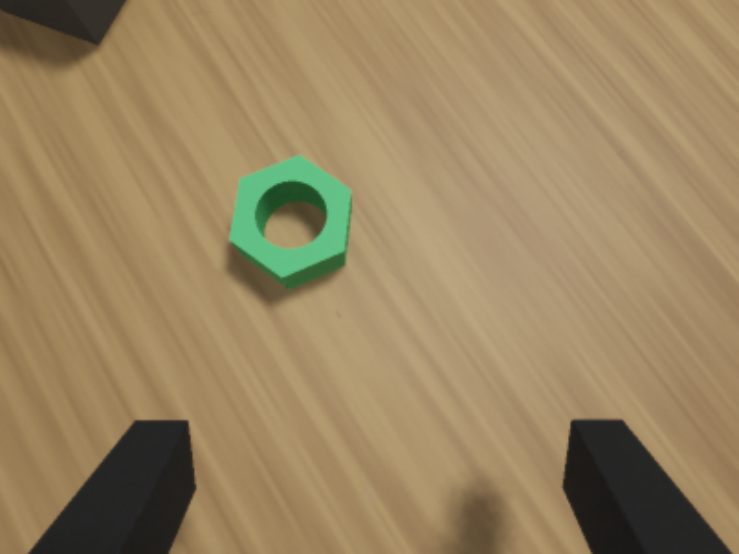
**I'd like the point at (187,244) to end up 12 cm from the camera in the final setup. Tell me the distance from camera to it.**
14.1 cm.

